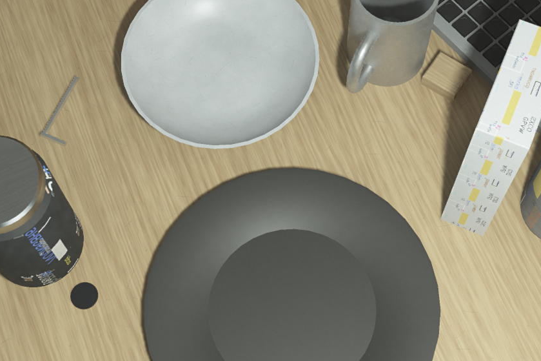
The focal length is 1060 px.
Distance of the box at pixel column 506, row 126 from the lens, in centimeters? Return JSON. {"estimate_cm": 70}
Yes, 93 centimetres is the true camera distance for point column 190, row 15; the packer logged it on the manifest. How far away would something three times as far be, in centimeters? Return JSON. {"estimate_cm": 279}
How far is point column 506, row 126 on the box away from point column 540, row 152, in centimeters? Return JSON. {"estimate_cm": 20.4}
